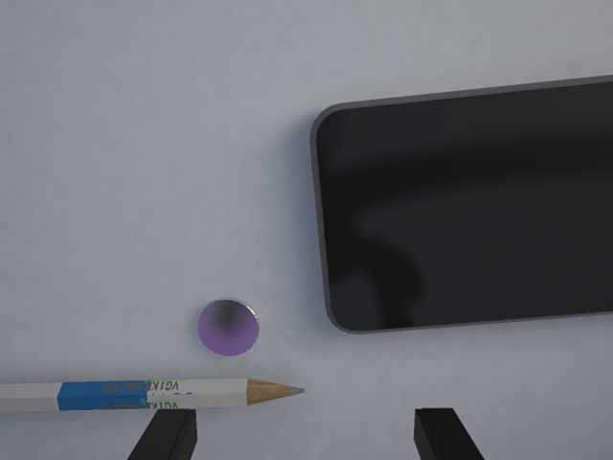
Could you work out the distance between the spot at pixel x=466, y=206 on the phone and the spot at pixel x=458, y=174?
1 centimetre

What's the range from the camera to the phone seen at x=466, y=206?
13.3 centimetres

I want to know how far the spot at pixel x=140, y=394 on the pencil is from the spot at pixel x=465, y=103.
14.2 centimetres

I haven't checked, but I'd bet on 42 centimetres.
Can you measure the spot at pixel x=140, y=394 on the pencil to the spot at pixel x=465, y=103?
14.2 centimetres

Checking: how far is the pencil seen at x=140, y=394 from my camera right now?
14.9 centimetres

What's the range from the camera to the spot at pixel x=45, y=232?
14.7 centimetres

